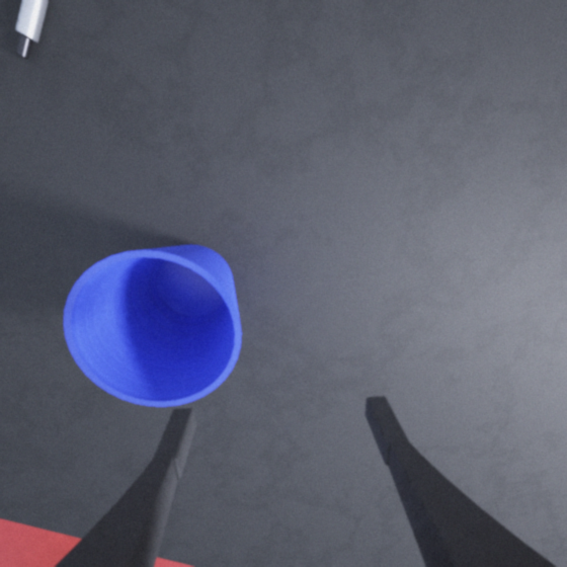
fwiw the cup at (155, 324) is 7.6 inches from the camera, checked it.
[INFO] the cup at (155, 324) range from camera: 7.6 inches.
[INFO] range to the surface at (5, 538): 42.7 inches.
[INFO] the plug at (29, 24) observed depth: 6.3 inches.
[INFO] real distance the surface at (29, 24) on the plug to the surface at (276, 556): 18.2 inches.
